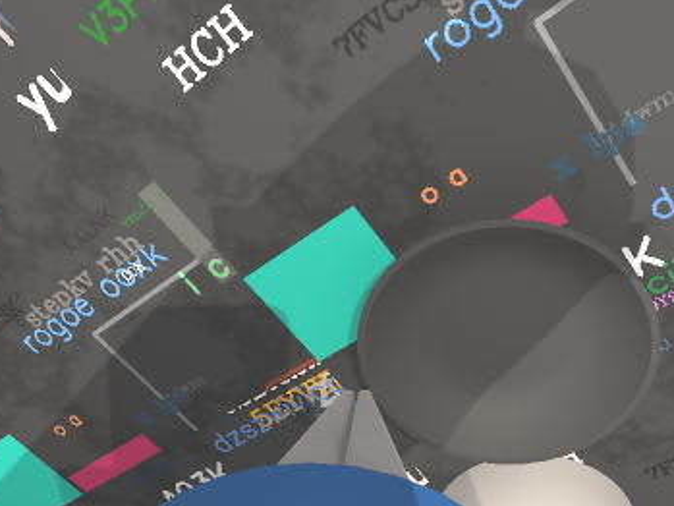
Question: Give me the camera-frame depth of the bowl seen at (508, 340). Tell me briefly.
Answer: Roughly 248 mm.

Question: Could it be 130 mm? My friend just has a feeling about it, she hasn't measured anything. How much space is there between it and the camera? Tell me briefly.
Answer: About 248 mm.

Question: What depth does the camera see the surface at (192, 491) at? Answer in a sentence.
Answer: The surface at (192, 491) sits about 71 mm away.

